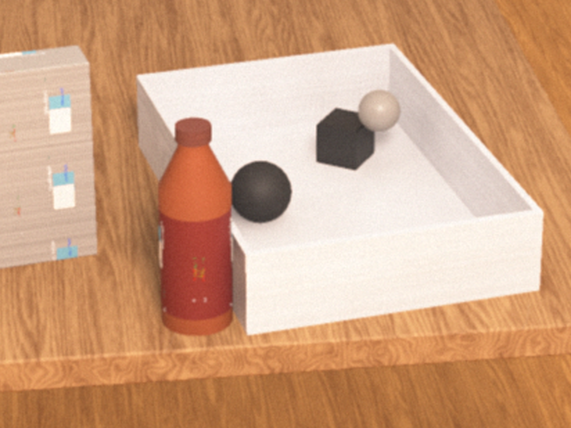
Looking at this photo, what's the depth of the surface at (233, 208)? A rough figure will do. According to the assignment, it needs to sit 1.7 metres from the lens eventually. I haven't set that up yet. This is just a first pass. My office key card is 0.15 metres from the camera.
2.1 metres
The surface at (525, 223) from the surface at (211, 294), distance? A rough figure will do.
0.3 metres
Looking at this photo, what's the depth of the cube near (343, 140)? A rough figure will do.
2.2 metres
